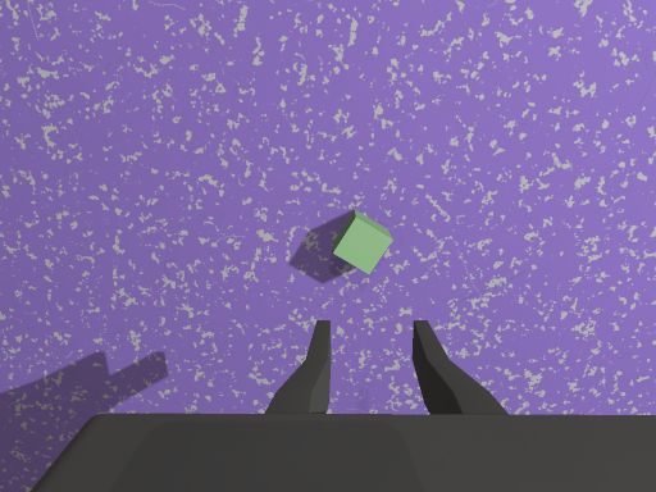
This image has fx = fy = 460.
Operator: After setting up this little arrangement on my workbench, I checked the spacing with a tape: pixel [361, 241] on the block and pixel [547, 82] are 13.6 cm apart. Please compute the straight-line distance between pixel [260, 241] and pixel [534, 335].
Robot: 18.5 cm
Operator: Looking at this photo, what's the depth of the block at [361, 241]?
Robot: 25.8 cm
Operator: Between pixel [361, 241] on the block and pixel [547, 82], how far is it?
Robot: 13.6 cm
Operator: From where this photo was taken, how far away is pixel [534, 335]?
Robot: 29.8 cm
